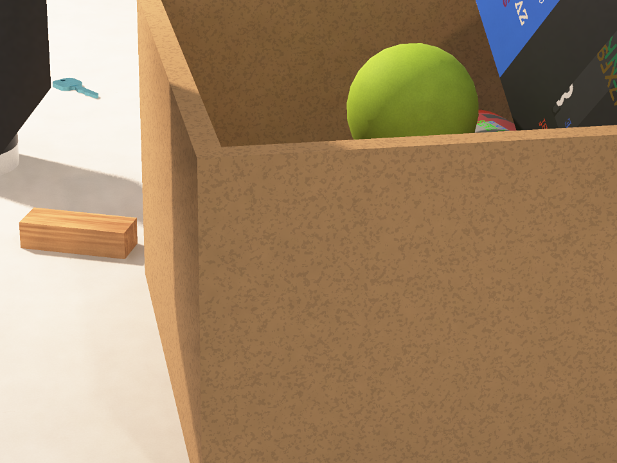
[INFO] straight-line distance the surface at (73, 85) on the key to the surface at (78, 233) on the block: 31.6 cm
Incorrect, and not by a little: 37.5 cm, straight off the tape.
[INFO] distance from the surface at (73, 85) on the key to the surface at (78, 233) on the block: 37.5 cm
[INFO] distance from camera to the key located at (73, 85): 148.2 cm
